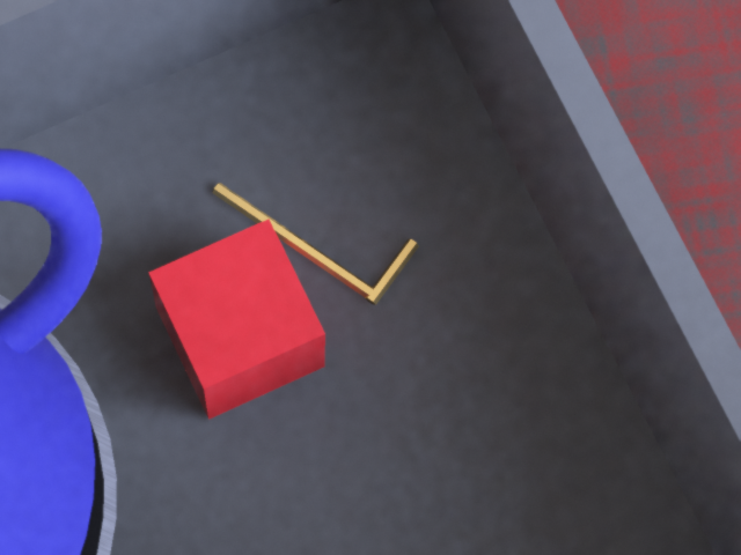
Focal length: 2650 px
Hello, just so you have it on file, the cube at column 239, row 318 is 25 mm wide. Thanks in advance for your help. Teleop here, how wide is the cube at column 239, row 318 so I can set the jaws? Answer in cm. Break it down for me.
Physical size = 2.5 cm (as stated)
There's nothing to calculate: the width is 2.5 cm.
